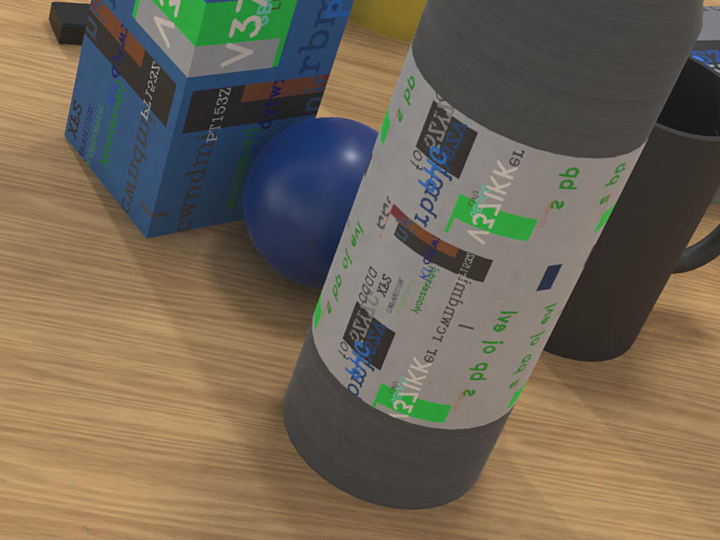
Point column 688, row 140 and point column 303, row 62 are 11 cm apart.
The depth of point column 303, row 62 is 40.2 cm.
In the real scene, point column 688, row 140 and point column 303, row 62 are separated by 11 cm, point to point.
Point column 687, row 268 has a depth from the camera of 44.8 cm.
